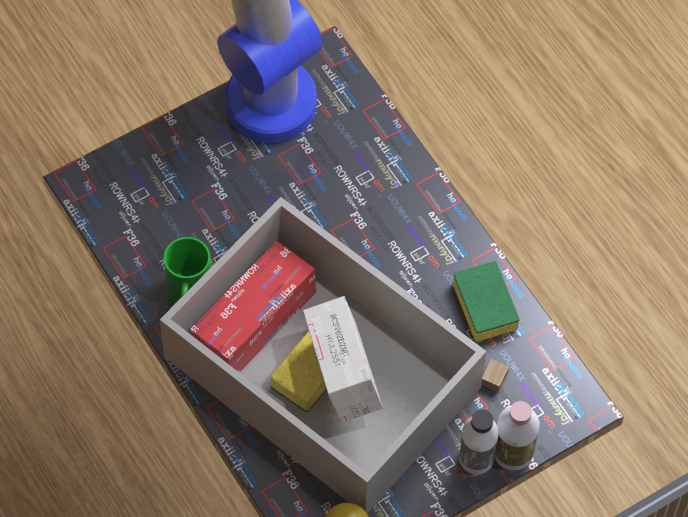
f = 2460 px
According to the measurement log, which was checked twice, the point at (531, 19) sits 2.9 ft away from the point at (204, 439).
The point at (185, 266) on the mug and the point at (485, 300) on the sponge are 1.2 ft apart.
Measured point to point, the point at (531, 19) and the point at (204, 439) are 2.9 ft apart.
